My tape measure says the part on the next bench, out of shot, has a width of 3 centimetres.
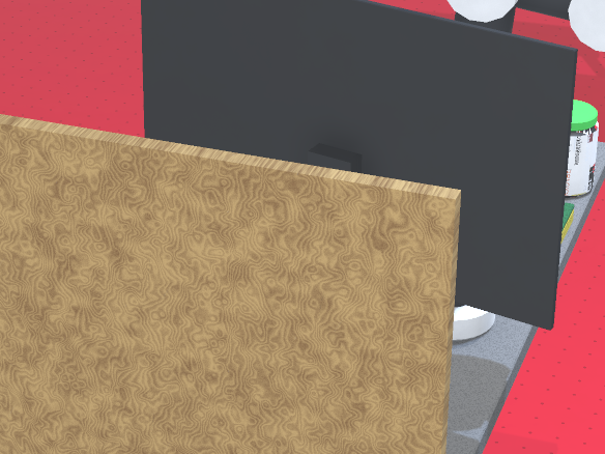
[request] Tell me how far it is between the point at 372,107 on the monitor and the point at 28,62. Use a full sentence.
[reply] The vector from the point at 372,107 on the monitor to the point at 28,62 has a length of 280 centimetres.
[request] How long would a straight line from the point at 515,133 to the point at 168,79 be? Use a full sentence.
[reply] Going straight from the point at 515,133 to the point at 168,79 covers 44 centimetres.
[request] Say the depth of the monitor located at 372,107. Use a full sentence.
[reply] Relative to the camera, the monitor located at 372,107 sits at a depth of 209 centimetres.
